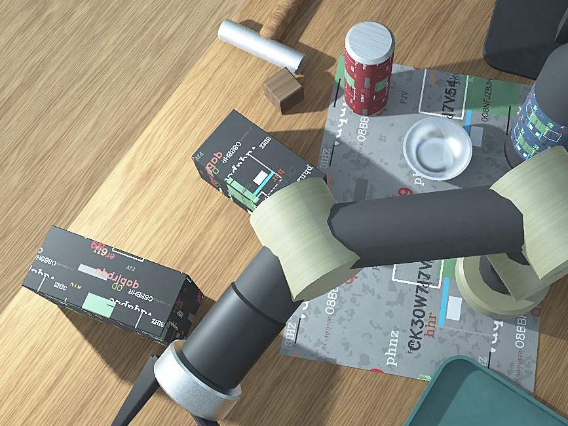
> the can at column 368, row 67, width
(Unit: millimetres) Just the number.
50
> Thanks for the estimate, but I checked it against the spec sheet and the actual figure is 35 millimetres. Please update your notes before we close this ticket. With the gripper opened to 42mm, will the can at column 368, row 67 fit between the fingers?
Yes.
